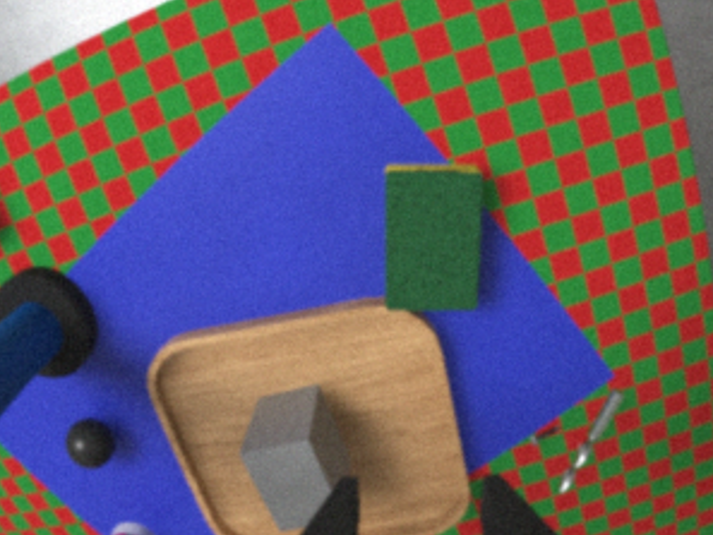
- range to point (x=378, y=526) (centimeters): 52.1
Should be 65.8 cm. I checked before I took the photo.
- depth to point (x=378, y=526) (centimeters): 65.8
